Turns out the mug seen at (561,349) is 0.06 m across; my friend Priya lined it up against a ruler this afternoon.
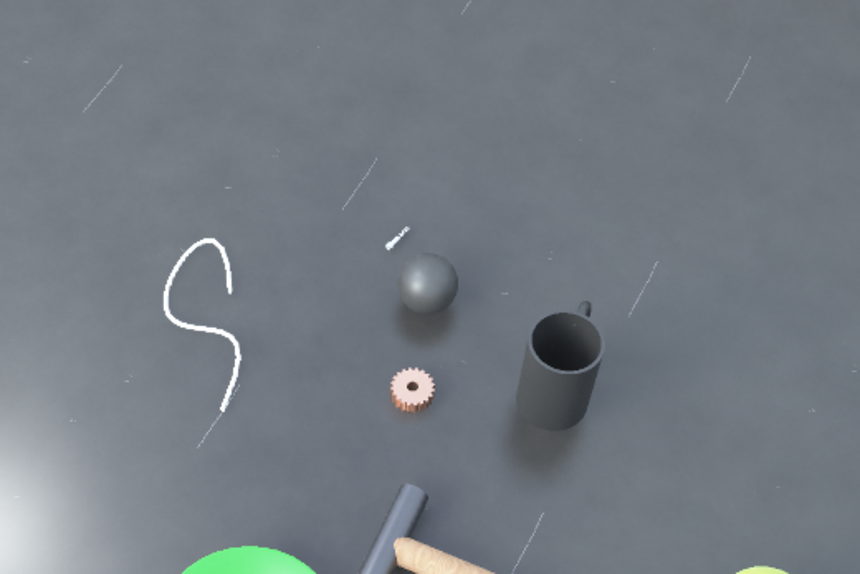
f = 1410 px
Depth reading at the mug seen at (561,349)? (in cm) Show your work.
Real size = 6.0 cm (given)
Edge pixels: (525, 357), (598, 372)
Apparent size = √((598 − 525)² + (372 − 357)²) = 75 px
Depth = focal length × real size / apparent size = 1410 × 6.0 / 75 = 112.8 cm
